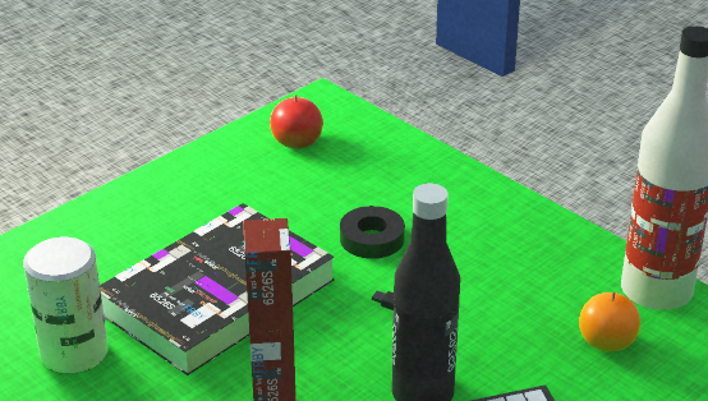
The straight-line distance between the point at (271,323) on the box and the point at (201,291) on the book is 21 cm.
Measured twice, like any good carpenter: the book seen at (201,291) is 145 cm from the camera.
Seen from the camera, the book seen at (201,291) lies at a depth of 145 cm.
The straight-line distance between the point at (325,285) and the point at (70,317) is 28 cm.
